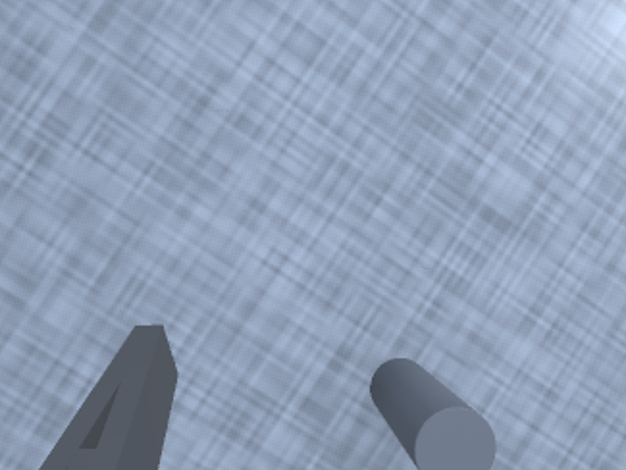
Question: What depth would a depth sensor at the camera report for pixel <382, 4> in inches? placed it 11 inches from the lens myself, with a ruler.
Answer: 11 inches from the camera.

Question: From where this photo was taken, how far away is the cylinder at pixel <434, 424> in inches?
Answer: 7.7 inches from the camera.

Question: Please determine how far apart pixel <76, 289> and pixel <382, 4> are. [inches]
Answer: Straight line: 7.6 inches.

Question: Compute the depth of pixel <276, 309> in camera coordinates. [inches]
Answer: The depth is 10.8 inches.

